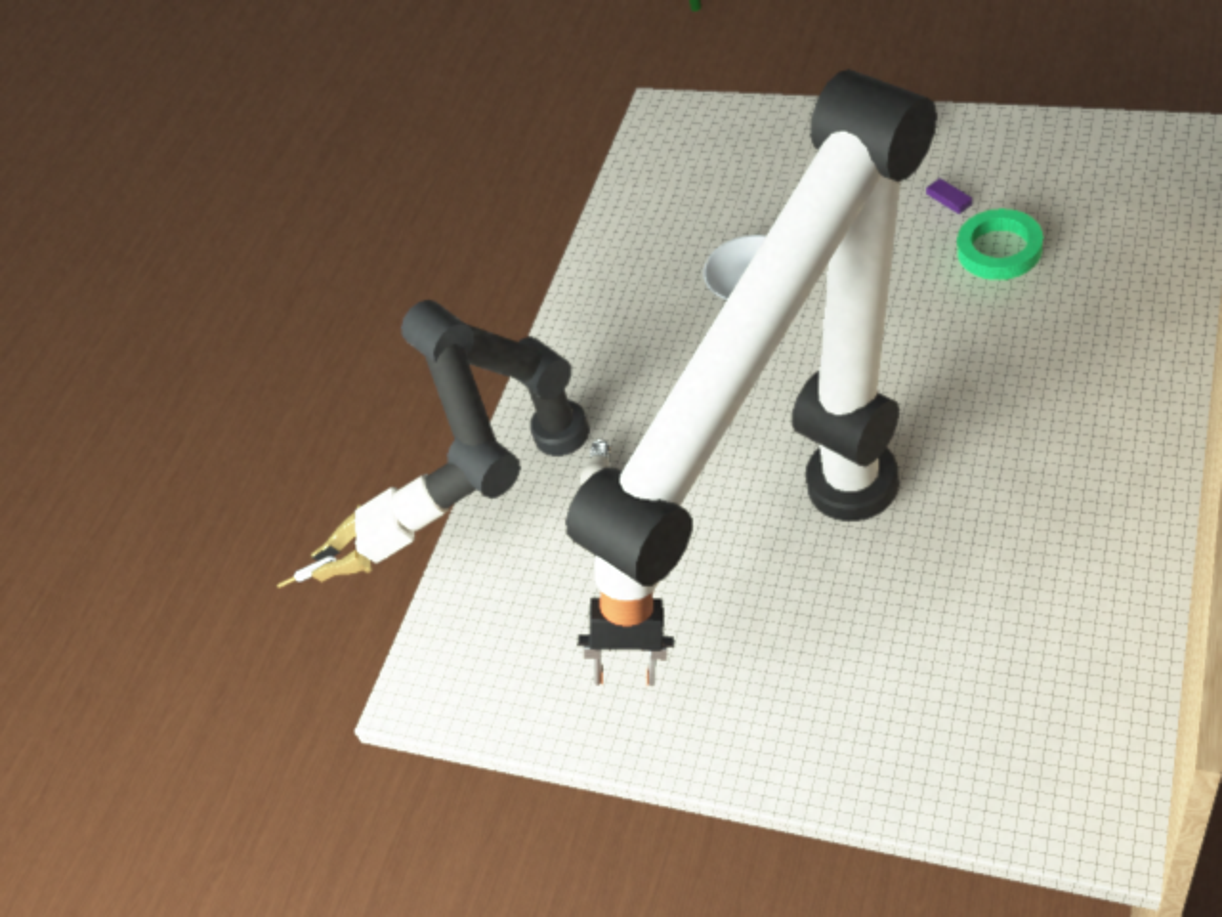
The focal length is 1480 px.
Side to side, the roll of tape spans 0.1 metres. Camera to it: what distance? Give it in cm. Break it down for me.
Actual size ≈ 10.0 cm (from the question)
Edges: (957, 244), (1041, 244)
Size in pixels = 1041 - 957 = 84 px
Depth = focal length × actual size / size in pixels = 1480 × 10.0 / 84 = 176.2 cm
